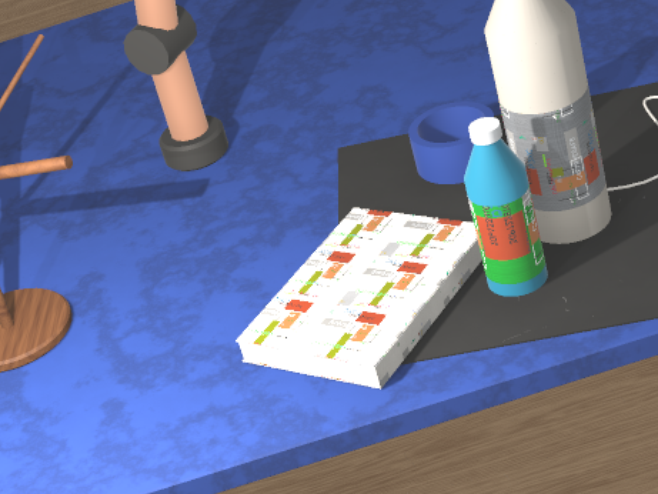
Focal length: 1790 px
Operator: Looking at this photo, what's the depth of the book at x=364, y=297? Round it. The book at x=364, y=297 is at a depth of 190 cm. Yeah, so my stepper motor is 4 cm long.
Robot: 190 cm
